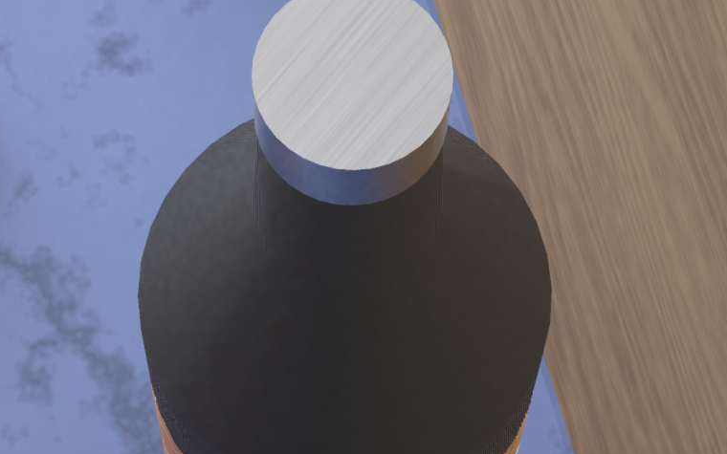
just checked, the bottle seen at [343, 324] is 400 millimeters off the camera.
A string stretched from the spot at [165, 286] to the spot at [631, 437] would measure 748 millimeters.
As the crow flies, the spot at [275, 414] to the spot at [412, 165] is 70 millimeters.
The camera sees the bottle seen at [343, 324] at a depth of 400 millimeters.
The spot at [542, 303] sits 433 millimeters from the camera.
